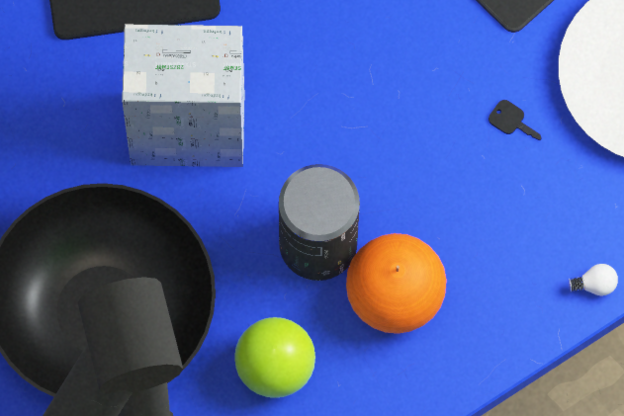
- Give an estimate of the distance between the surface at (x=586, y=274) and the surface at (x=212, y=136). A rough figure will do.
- Around 0.3 metres
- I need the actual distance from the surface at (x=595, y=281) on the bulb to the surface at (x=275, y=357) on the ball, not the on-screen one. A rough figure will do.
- Around 0.3 metres
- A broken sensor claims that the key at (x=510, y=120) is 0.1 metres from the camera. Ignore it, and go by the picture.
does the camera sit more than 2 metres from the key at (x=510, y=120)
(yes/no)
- Yes
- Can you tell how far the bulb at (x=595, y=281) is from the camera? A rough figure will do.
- Around 3 metres
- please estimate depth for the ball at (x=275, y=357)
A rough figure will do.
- Around 3 metres
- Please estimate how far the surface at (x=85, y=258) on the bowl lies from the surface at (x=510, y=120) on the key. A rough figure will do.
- Around 0.4 metres
